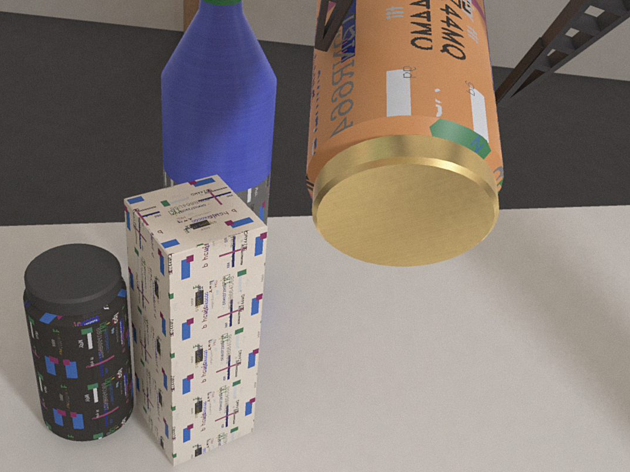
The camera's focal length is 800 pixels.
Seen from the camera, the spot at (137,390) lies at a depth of 0.62 m.
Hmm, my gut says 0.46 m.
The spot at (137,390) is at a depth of 0.62 m.
